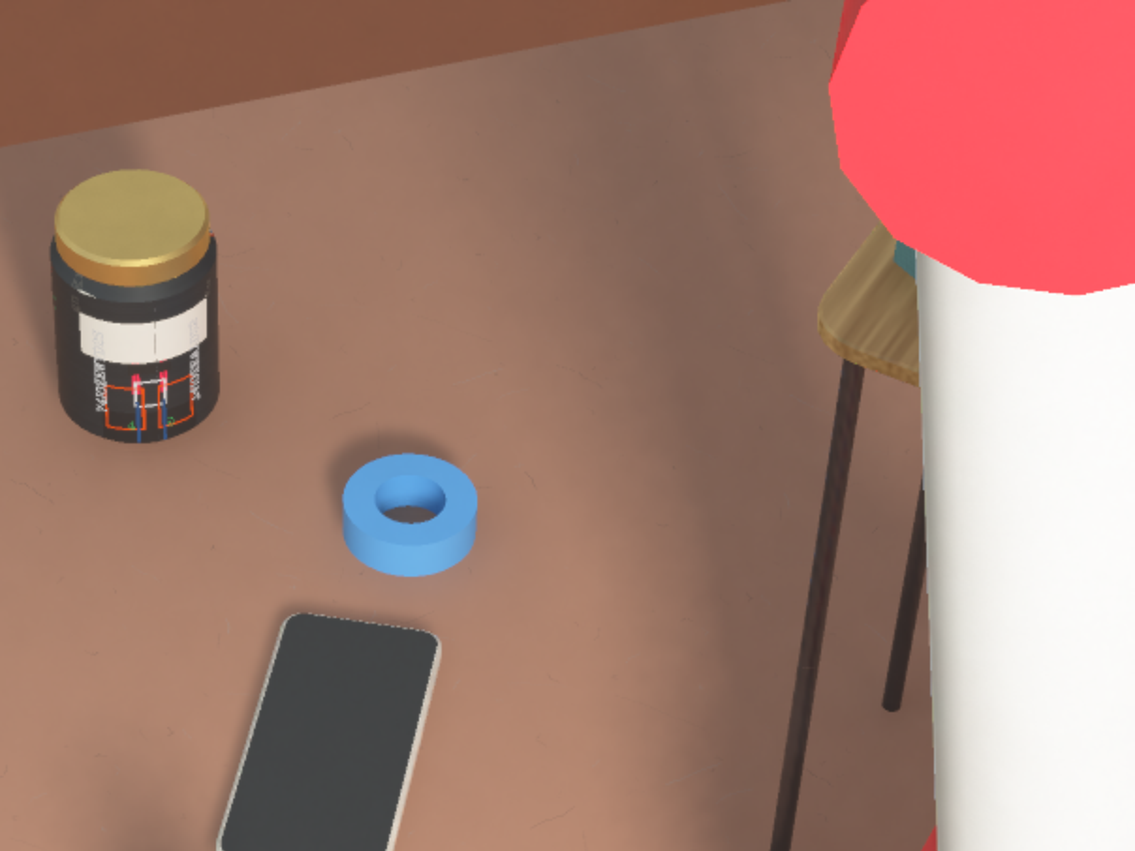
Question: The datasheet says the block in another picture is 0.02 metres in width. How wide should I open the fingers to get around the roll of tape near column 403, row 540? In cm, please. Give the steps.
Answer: Distance from the camera: about 150.4 cm
Opposite edges: (342, 515), (476, 515)
Span in pixels = 476 - 342 = 134 px
Focal length: about 3380 px
True span = distance from the camera * span in pixels / focal length = 150.4 * 134 / 3380 = 6.0 cm
